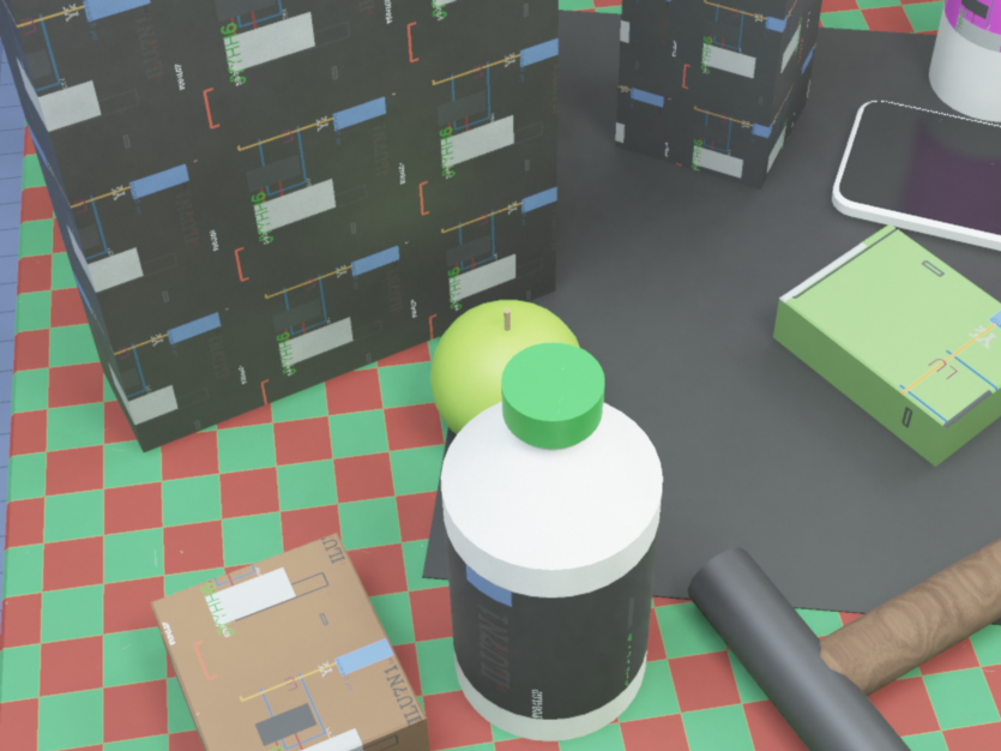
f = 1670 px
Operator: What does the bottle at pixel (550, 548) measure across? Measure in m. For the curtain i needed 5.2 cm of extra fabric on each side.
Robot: I'd put it at 0.065 metres.
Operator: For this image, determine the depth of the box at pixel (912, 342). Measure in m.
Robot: Roughly 0.666 metres from the viewpoint.
